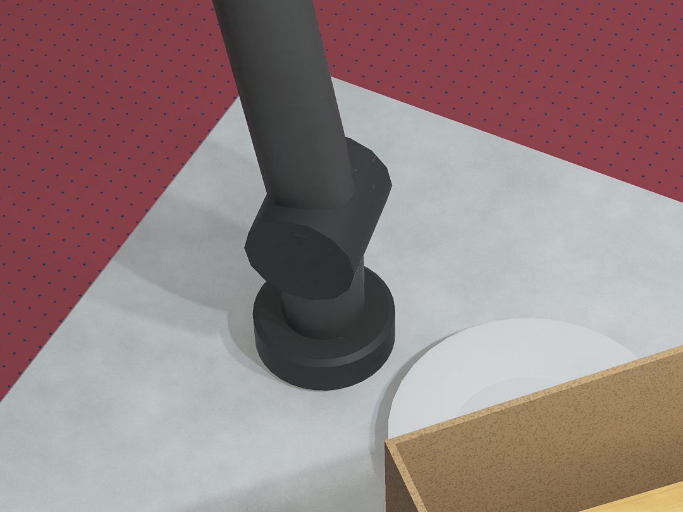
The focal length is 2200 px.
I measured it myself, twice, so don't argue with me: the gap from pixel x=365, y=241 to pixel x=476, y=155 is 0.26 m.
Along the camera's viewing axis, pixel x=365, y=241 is 1.47 m out.
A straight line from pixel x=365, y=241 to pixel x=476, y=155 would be 0.26 m long.
